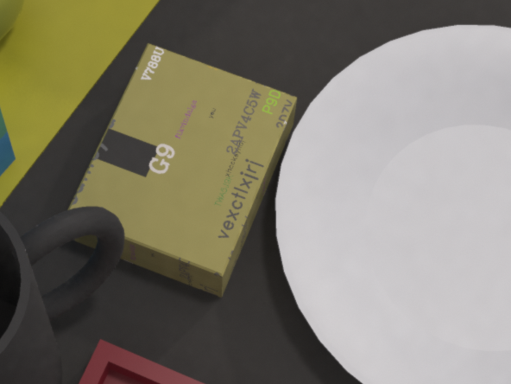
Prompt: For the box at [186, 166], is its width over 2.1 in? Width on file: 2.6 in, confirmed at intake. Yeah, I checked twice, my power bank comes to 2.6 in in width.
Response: yes

